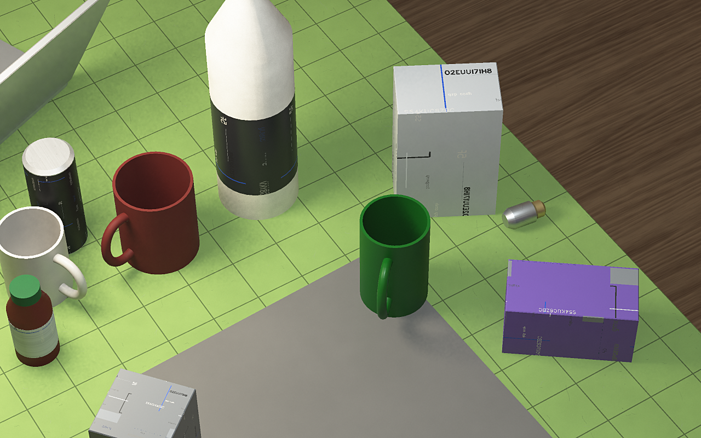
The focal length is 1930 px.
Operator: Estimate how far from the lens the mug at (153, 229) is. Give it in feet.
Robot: 6 feet.
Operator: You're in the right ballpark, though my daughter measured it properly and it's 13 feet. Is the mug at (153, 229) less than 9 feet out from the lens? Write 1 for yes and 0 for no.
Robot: 0
